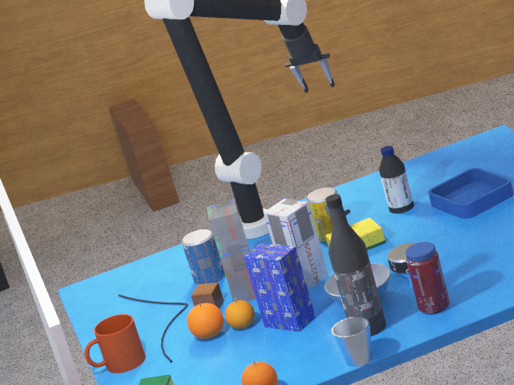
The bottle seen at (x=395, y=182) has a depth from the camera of 363cm.
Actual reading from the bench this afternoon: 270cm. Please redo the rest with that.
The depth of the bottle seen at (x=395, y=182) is 270cm.
